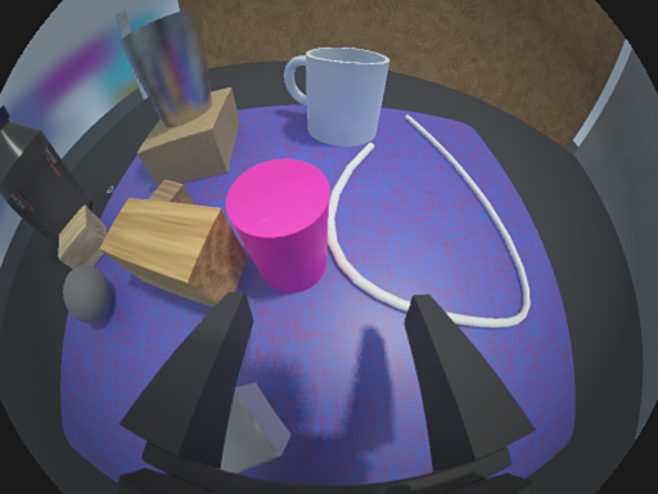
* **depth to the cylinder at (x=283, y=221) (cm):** 7.2
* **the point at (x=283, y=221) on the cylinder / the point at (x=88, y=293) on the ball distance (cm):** 13.7
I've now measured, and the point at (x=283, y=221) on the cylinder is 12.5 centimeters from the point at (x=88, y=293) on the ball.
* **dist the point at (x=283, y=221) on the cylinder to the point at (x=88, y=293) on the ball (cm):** 12.5
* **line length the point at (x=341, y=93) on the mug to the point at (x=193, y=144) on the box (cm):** 10.5
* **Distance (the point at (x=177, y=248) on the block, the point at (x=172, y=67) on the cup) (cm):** 11.5
